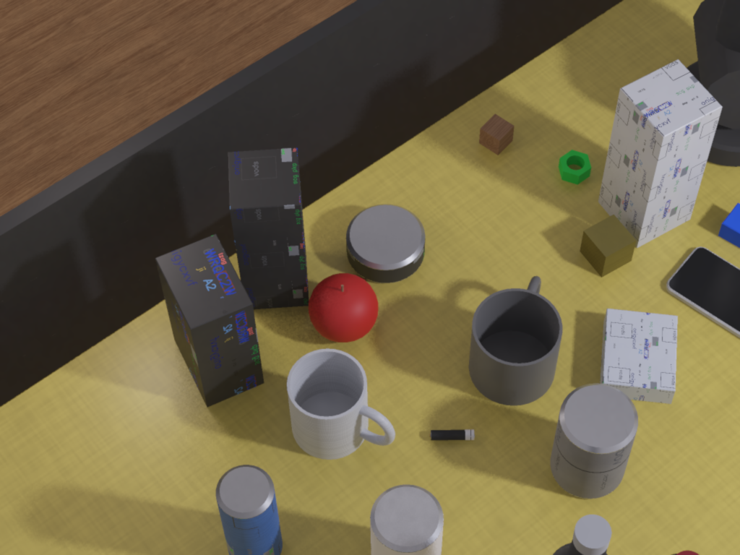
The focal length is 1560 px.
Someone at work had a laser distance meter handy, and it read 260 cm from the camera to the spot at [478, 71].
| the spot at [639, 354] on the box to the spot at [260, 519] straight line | 58 cm |
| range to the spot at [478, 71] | 260 cm |
